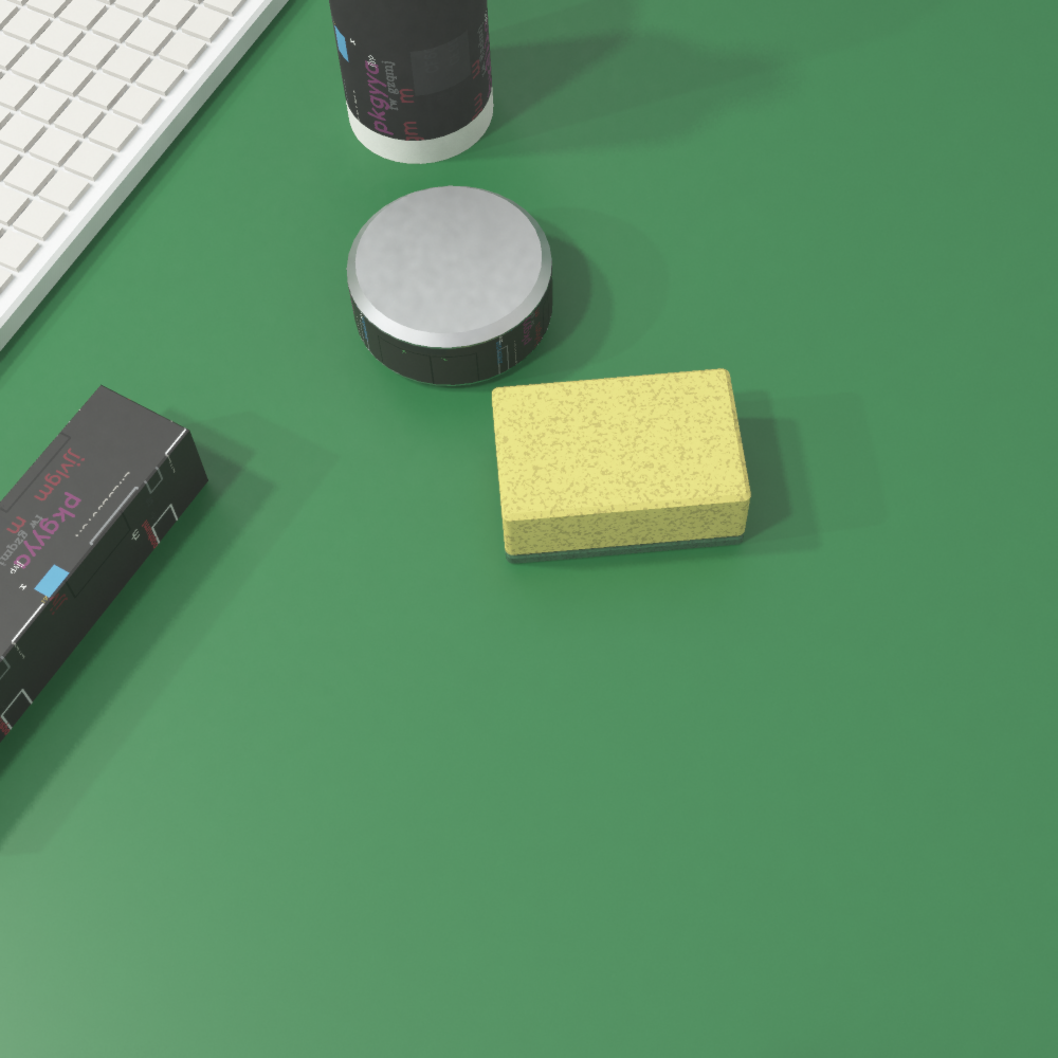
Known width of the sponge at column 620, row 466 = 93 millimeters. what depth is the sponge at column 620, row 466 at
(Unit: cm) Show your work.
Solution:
True size = 9.3 cm (your figure)
Edges: (498, 476), (743, 455)
Apparent size = √((743 − 498)² + (476 − 455)²) = 246 px
Focal length ≈ 1660 px
Distance from the camera = focal length × true size ÷ apparent size = 1660 × 9.3 ÷ 246 = 62.8 cm
